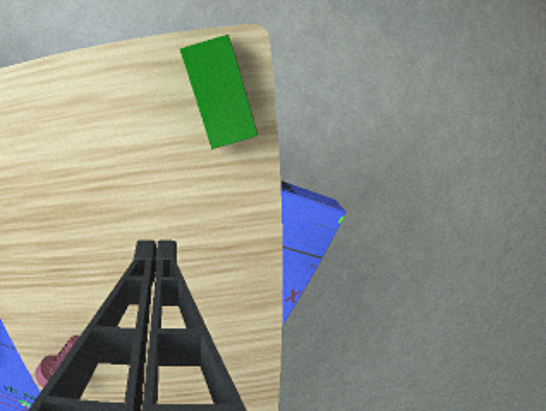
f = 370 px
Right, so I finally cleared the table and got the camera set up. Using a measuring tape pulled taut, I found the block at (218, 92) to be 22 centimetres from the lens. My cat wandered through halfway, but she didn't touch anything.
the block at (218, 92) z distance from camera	22 centimetres
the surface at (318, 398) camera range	165 centimetres
